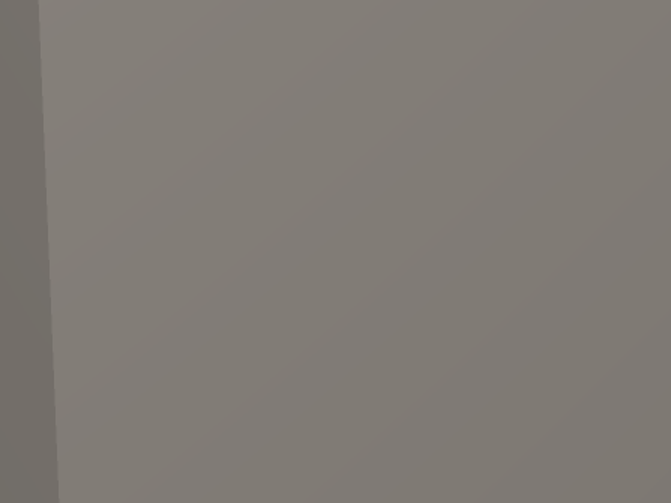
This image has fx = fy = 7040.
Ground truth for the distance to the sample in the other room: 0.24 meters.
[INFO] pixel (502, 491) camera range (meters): 2.28
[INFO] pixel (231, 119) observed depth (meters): 2.18
